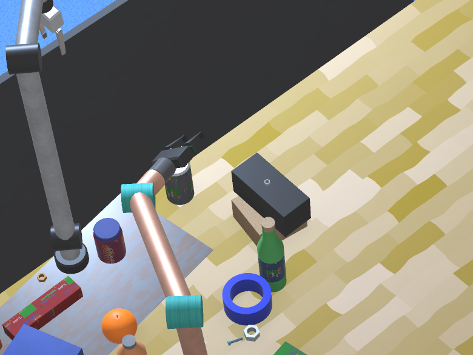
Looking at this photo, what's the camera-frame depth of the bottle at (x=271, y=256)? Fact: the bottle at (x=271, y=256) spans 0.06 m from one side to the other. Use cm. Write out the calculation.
Real size = 6.0 cm (your figure)
Edges: (258, 255), (284, 253)
Size in pixels = sqrt((284 - 258)^2 + (255 - 253)^2) = 26 px
Focal length ≈ 1790 px
Depth = focal length * real size / size in pixels = 1790 * 6.0 / 26 = 413.1 cm
